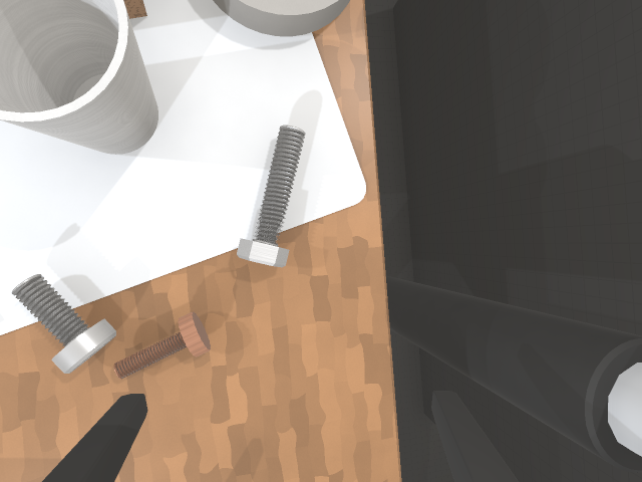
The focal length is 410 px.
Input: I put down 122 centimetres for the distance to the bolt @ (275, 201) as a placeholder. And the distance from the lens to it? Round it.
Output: 23 centimetres
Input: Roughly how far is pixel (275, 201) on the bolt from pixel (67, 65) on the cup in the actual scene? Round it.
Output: 13 centimetres
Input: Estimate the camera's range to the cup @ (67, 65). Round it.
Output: 21 centimetres
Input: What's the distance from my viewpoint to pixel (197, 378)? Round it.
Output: 24 centimetres
